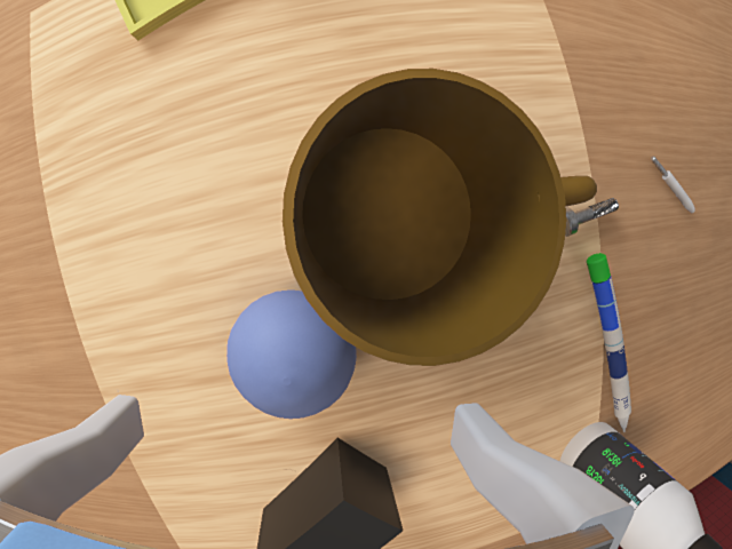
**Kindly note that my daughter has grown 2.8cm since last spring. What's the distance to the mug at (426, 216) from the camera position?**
Approx. 19cm

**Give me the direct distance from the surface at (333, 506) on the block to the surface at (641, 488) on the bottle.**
Approx. 17.3cm

